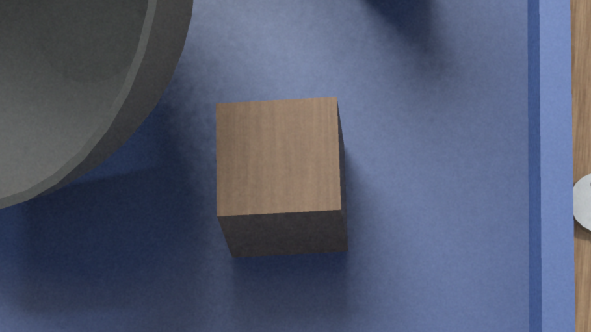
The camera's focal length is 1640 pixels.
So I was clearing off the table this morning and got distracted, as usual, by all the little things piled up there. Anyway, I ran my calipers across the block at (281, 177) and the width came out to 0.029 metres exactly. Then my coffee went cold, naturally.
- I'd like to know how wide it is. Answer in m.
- 0.029 metres wide.
